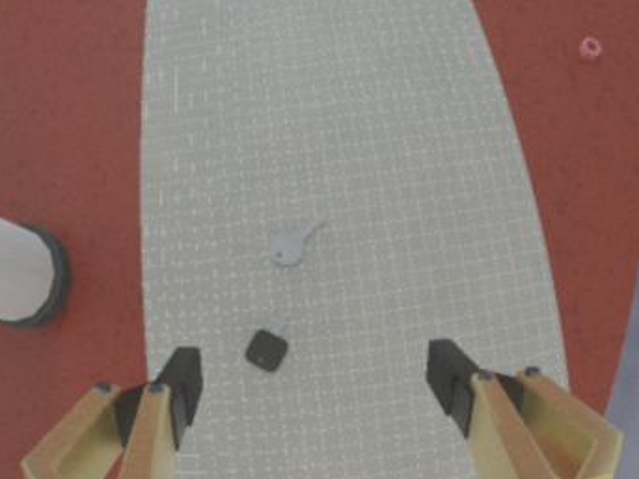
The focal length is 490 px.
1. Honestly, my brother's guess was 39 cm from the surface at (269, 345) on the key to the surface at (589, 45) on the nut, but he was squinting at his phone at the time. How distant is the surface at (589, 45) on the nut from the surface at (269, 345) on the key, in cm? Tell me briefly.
Around 41.2 cm, point to point.
